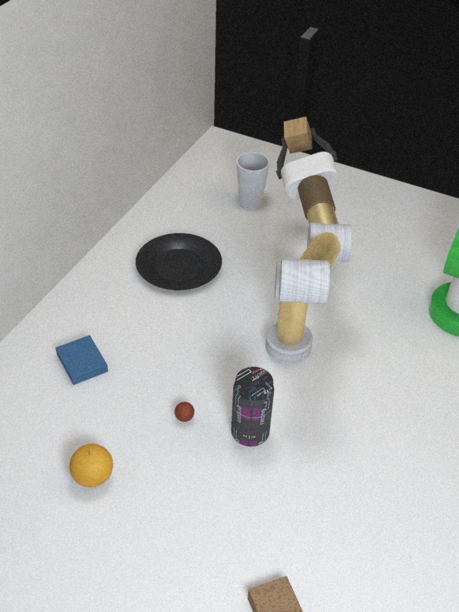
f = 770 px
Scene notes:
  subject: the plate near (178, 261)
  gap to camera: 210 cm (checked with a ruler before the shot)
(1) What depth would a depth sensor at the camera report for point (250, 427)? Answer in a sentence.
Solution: That's 162.5 cm.
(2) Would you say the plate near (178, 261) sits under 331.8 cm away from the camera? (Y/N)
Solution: Y
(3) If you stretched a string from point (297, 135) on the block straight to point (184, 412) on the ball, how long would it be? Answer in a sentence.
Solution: It comes to 75.6 cm.
